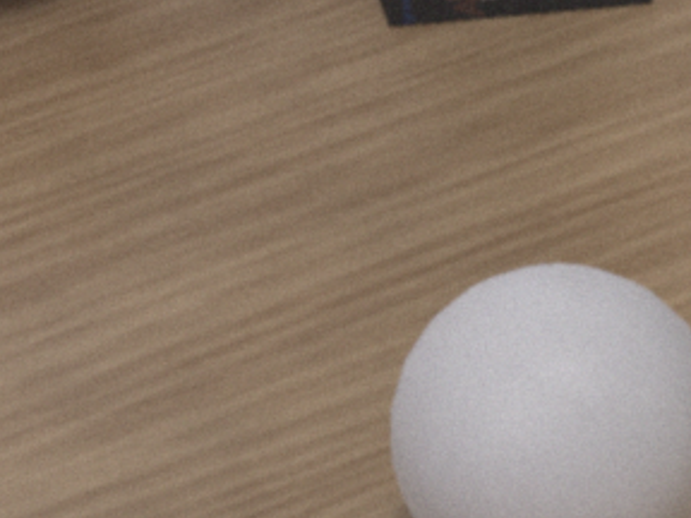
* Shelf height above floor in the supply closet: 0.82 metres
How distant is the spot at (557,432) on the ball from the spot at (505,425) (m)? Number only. 0.009
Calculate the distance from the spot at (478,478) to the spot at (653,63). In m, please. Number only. 0.204
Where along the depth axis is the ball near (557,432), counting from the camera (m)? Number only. 0.901
